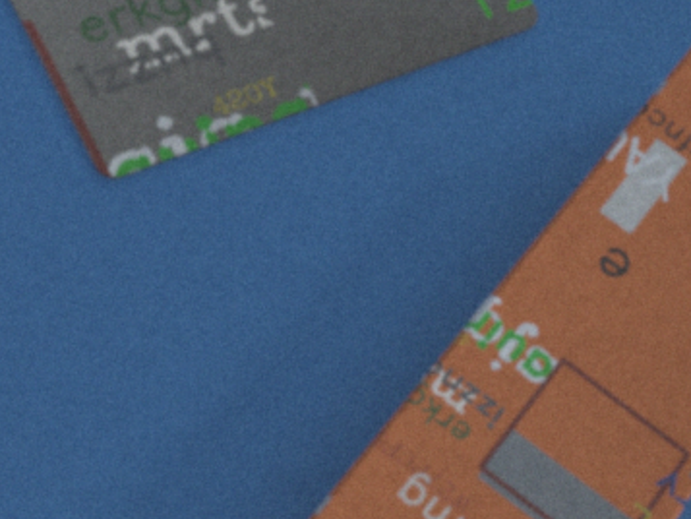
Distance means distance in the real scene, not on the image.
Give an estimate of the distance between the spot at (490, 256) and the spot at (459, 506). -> 3 in
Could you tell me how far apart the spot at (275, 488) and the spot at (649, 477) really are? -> 2.5 in
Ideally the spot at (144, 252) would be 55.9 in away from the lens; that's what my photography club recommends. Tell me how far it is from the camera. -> 13 in
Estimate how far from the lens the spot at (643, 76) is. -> 14.3 in
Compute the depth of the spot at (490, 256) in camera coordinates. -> 13.5 in
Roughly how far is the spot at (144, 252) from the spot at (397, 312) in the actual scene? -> 1.7 in
